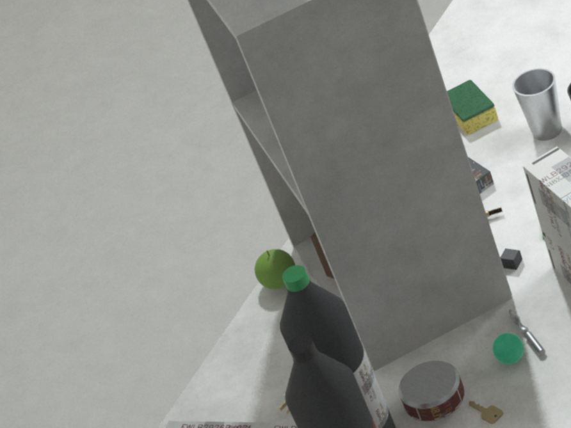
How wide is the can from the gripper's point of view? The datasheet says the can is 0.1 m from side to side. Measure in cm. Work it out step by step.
Actual span: about 10.0 cm, as given
There's nothing to calculate: the width is 10.0 cm.
